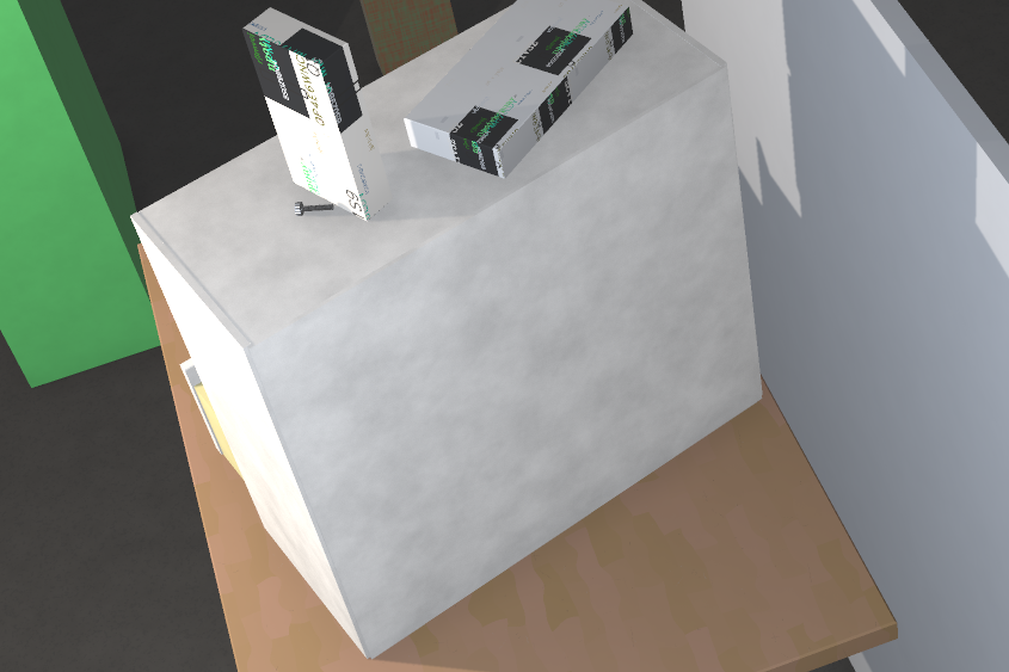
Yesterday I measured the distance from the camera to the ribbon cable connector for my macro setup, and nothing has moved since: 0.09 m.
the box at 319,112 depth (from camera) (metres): 1.52
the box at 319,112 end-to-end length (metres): 0.18
